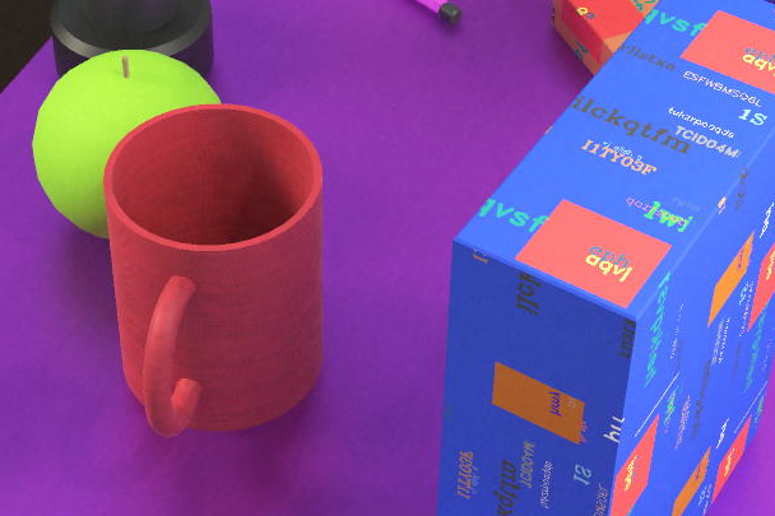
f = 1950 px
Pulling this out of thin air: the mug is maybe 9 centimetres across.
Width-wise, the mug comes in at 8 centimetres.
